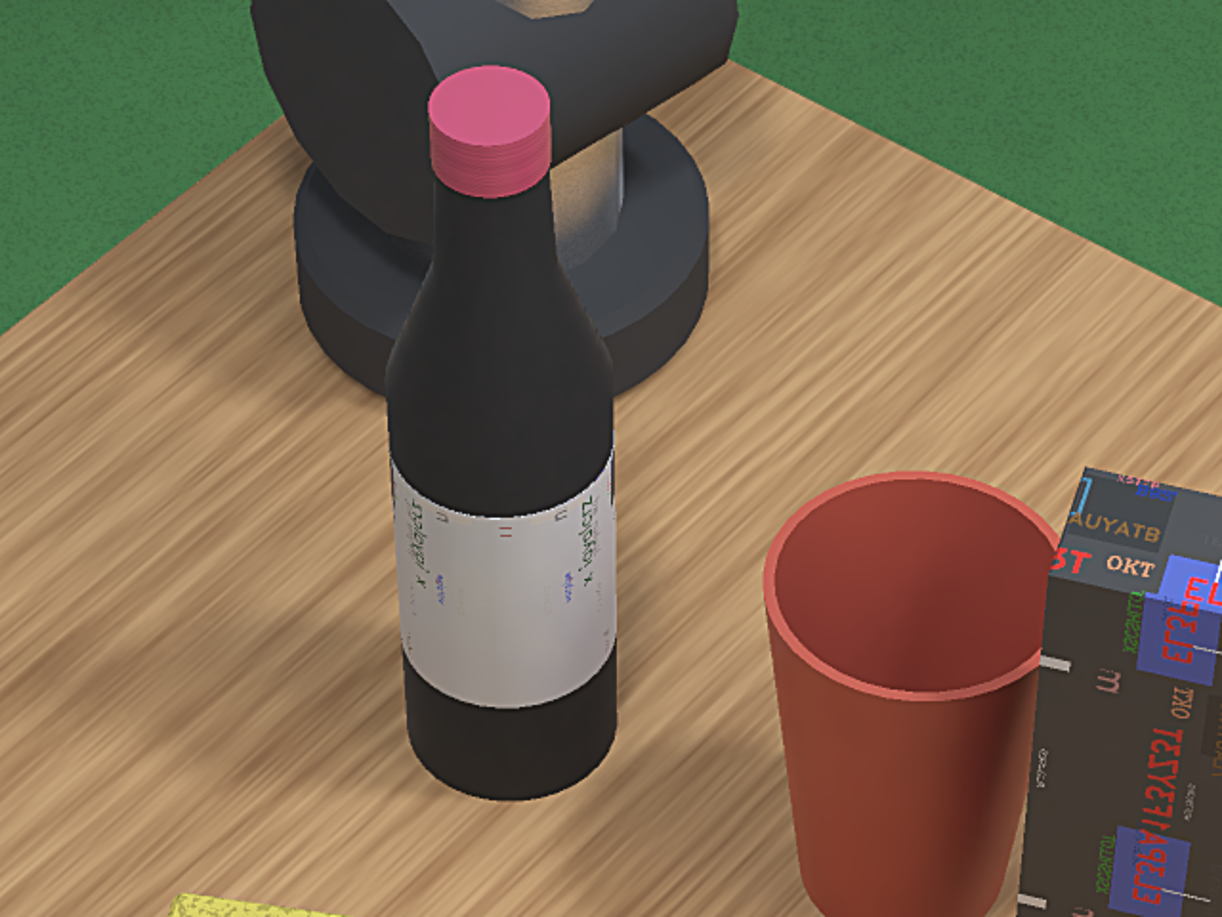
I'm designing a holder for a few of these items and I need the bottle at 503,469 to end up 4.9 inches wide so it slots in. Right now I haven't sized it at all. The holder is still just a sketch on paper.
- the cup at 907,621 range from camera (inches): 46.1
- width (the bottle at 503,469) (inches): 2.3
